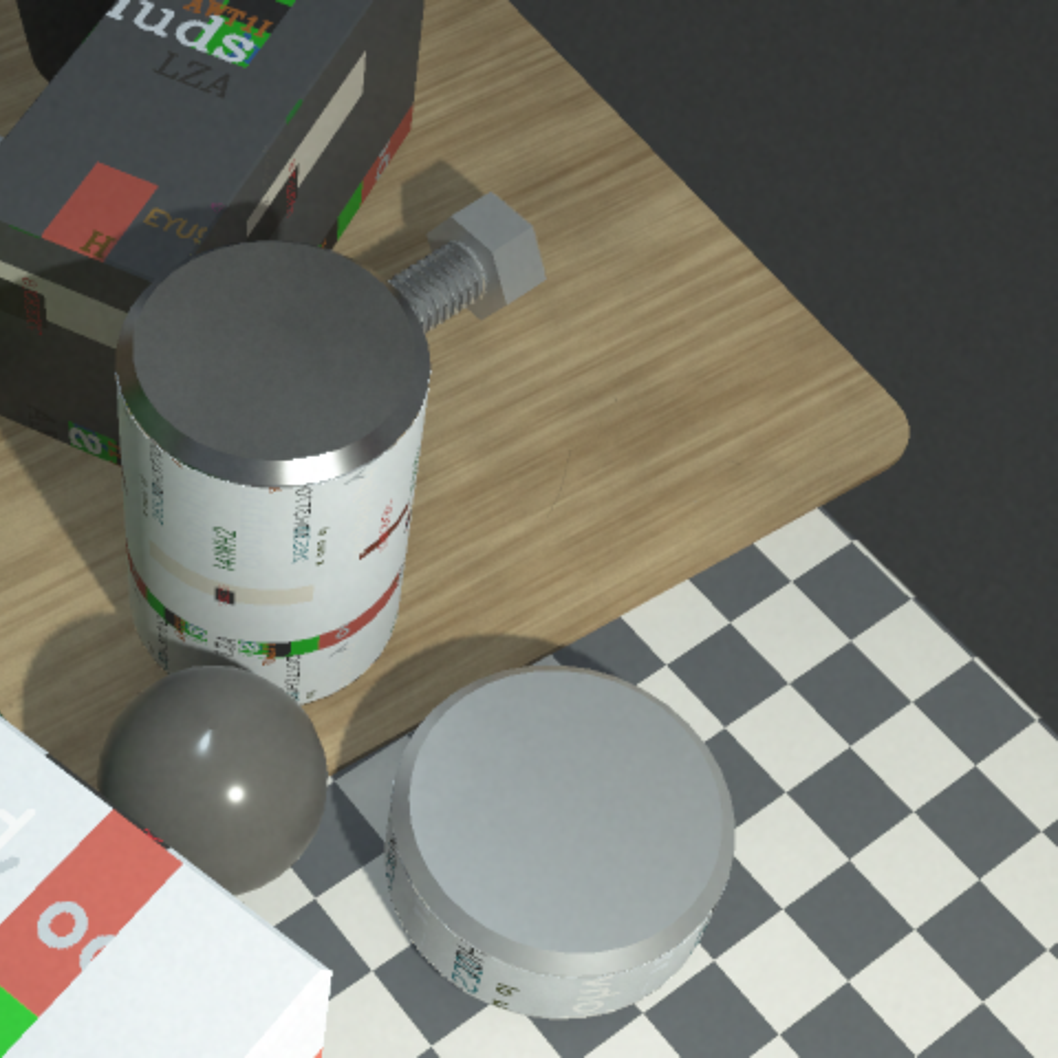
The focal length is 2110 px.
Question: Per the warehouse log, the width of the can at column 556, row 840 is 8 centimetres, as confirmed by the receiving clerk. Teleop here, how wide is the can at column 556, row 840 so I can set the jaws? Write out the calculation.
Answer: True size ≈ 8.0 cm (as stated)
Answer: 8.0 cm
